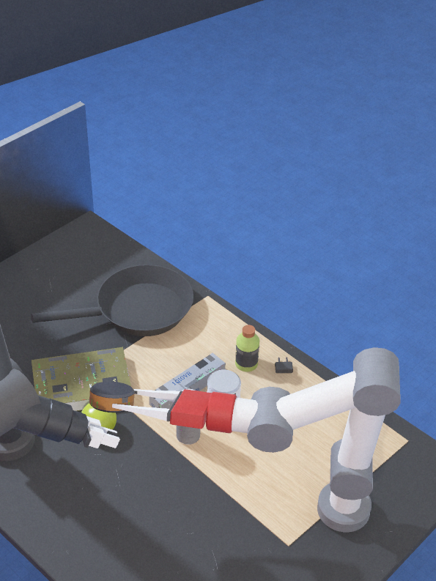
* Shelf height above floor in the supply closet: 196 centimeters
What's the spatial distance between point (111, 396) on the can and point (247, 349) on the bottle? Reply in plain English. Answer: Roughly 52 centimeters in a straight line.
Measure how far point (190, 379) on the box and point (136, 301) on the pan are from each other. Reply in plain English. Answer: That's roughly 33 centimeters.
